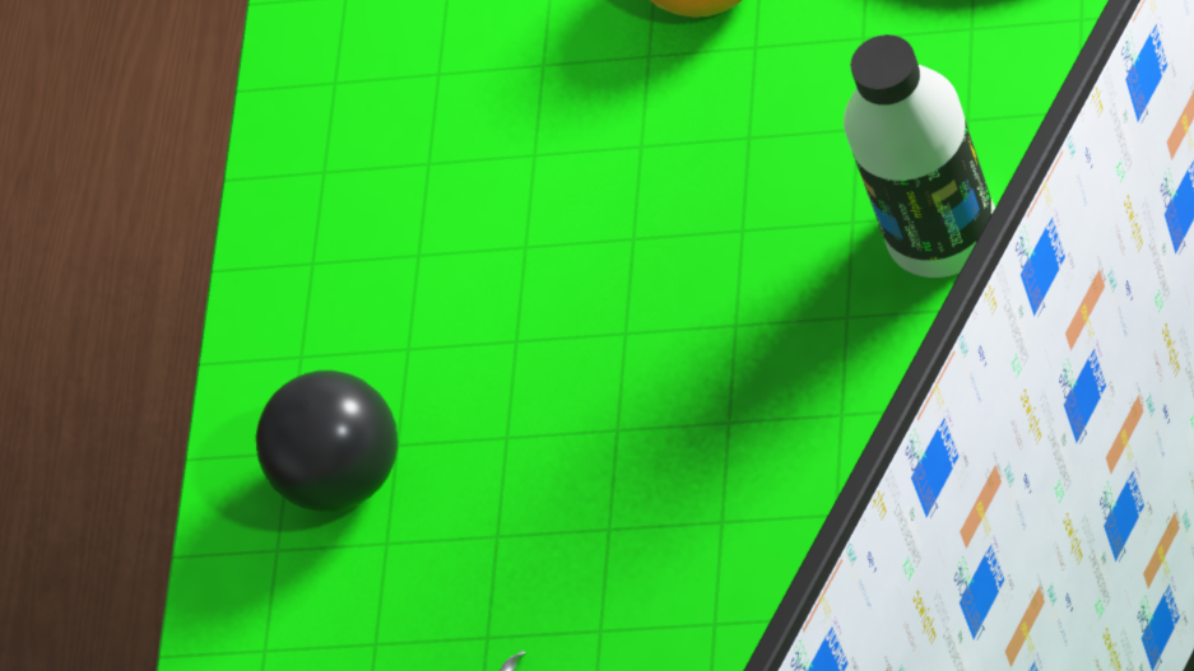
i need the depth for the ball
2.41 m

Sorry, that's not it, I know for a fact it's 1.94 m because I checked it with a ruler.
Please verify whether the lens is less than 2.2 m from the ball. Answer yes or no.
yes

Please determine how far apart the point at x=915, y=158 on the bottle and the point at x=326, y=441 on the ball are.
0.24 m

